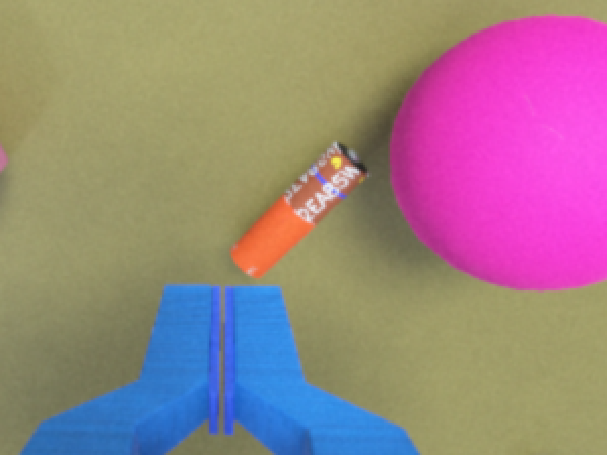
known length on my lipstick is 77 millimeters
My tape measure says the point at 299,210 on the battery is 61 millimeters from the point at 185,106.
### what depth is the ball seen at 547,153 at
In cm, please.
Approx. 15.6 cm.

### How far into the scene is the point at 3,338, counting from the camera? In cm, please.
Approx. 26.9 cm.

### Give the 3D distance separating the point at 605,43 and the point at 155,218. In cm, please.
Approx. 17.1 cm.

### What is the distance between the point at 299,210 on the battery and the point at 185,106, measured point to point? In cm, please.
6.1 cm.

